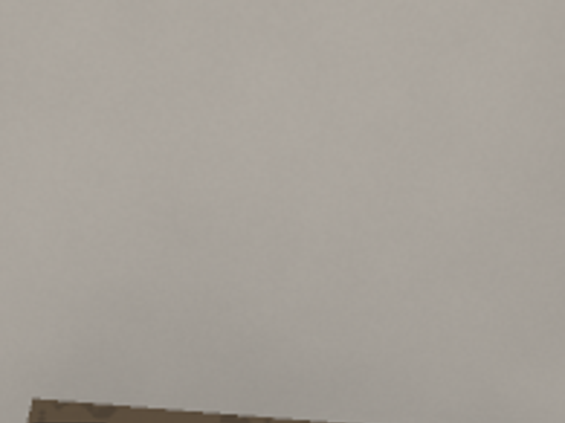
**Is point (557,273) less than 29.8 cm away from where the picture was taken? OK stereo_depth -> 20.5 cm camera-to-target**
Yes

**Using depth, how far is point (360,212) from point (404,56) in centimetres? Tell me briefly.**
Straight line: 3 cm.

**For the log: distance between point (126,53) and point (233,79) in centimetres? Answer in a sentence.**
It comes to 1.9 cm.

